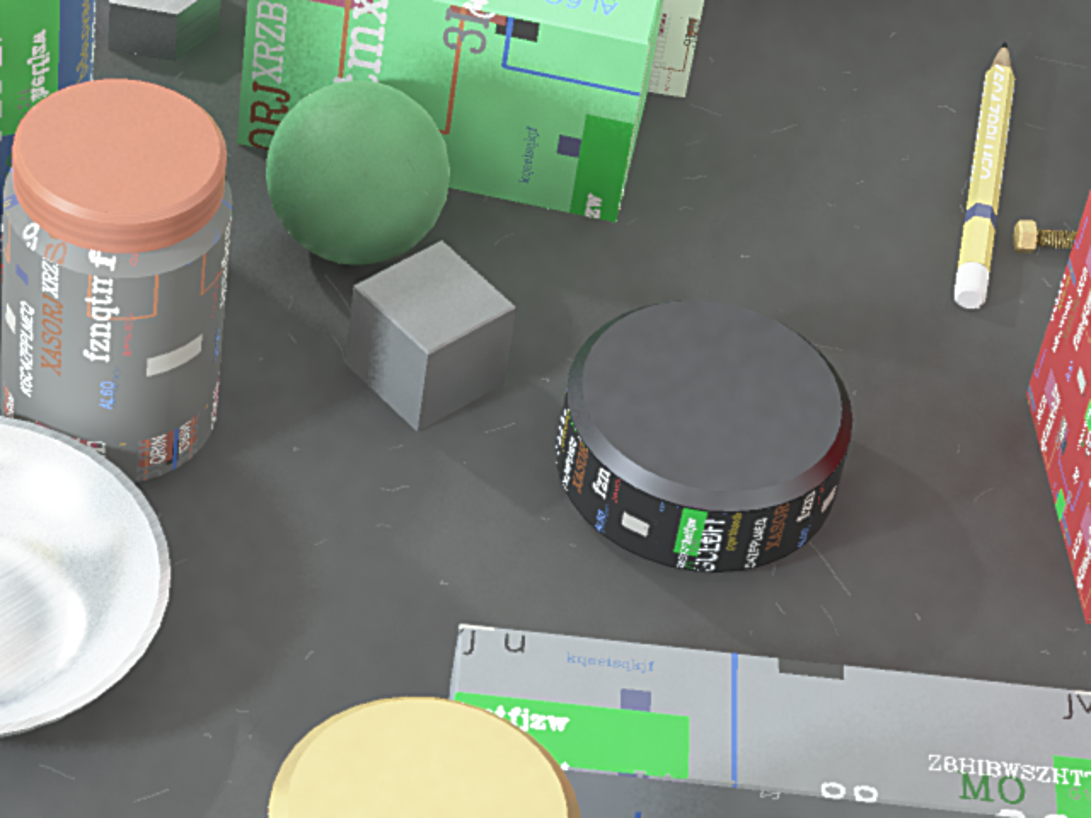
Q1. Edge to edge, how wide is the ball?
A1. I'd say 0.056 m.

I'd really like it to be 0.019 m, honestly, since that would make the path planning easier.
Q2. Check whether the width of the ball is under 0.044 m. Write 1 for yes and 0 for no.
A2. 0

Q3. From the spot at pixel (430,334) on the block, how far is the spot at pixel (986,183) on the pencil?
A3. I get 0.217 m.

